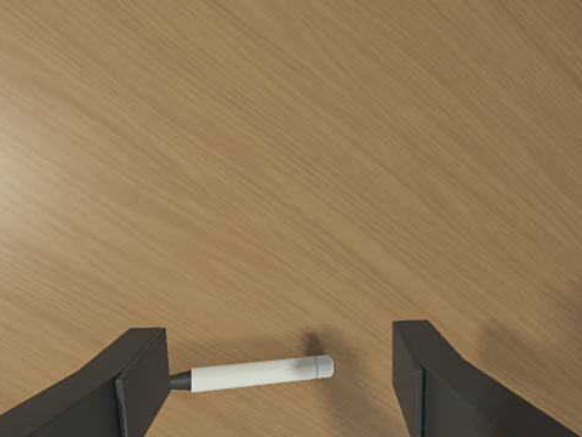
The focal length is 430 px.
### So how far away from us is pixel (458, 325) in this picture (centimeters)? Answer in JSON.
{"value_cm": 25.8}

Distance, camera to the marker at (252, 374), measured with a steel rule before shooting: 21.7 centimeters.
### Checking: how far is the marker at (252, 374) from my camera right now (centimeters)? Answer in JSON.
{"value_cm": 21.7}

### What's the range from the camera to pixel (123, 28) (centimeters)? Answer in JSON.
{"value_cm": 21.9}

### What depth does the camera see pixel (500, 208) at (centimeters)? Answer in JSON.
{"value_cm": 26.7}

